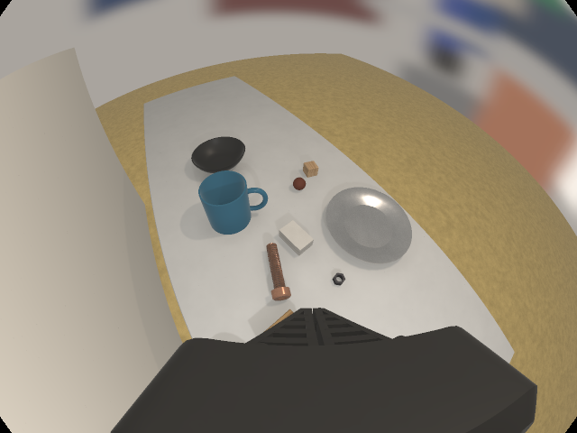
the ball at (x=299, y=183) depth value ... 47.5 centimeters.
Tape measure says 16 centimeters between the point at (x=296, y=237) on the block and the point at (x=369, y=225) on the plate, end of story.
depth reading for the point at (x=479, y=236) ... 121.3 centimeters.
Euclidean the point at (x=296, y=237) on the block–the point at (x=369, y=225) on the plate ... 16 centimeters.
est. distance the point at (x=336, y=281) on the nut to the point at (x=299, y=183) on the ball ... 21.9 centimeters.
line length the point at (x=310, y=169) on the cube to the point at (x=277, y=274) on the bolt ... 26 centimeters.
